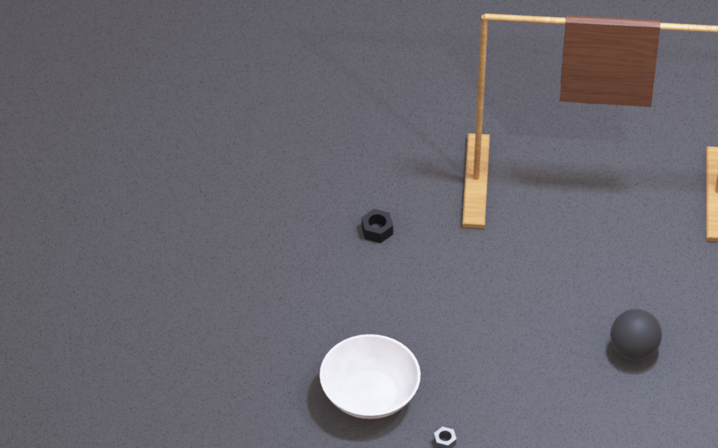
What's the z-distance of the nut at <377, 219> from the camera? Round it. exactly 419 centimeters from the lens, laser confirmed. 419 centimeters
